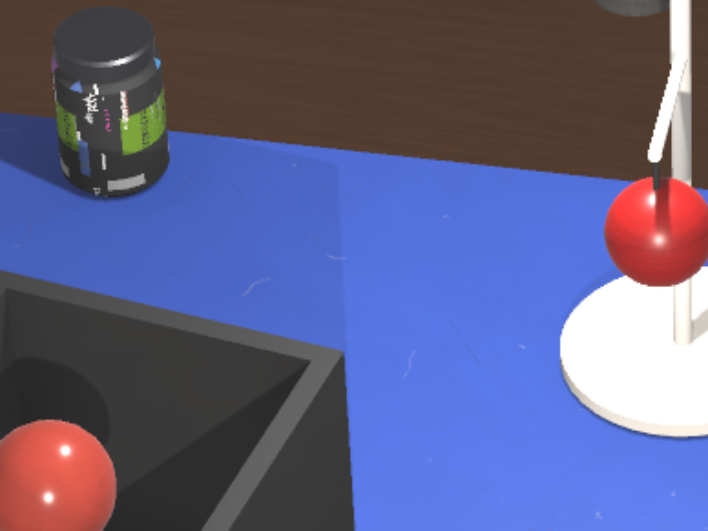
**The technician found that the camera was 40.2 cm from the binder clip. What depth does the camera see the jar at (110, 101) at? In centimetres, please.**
The jar at (110, 101) is at a depth of 303 cm.

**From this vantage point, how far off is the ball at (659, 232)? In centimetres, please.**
Measured from the camera, the ball at (659, 232) is 263 cm away.

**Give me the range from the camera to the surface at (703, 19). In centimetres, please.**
The surface at (703, 19) has a depth from the camera of 474 cm.

